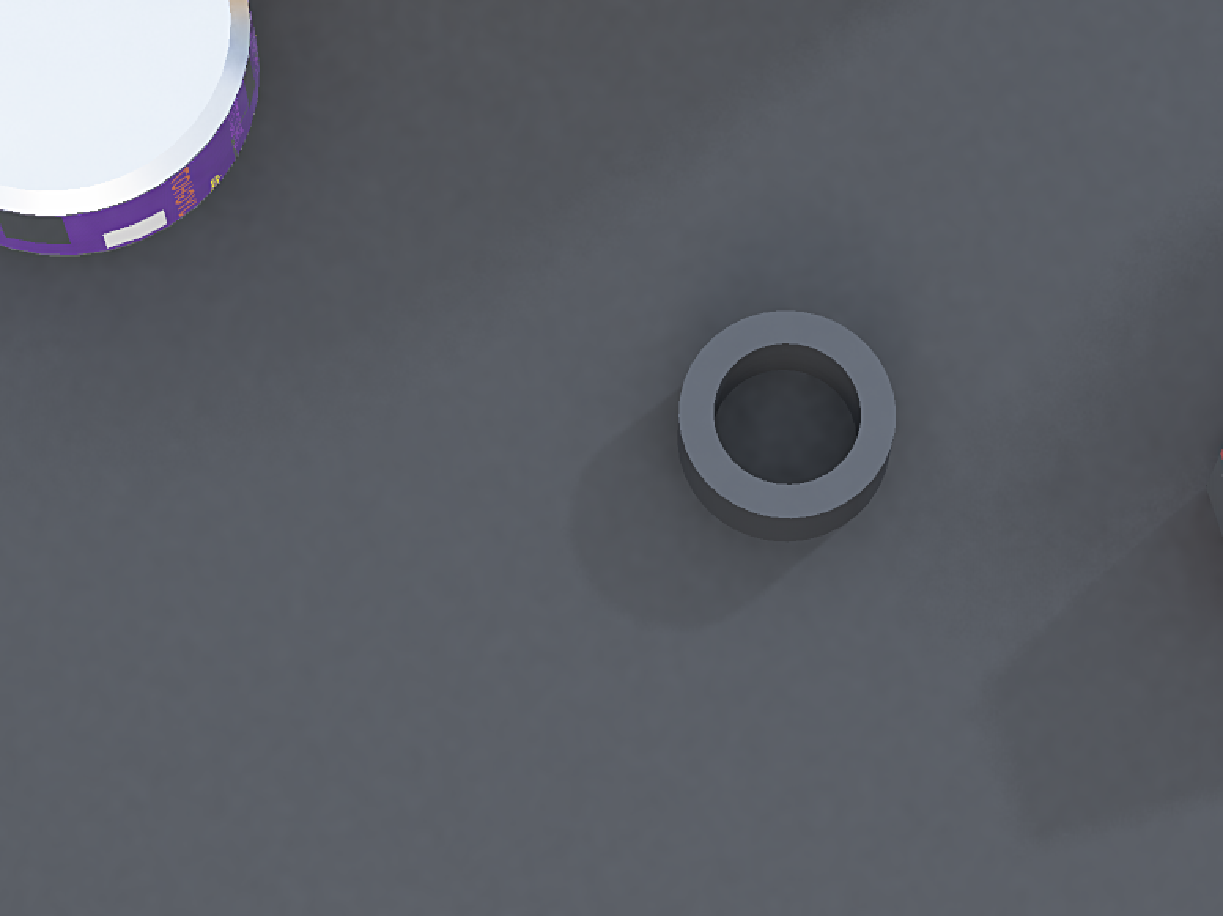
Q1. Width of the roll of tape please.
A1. 5 centimetres wide.

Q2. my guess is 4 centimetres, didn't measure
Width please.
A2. Around 5 centimetres, I'd say.

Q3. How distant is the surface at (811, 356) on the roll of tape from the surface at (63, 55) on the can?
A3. That's roughly 18 centimetres.

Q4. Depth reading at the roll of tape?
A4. Close to 97 centimetres.

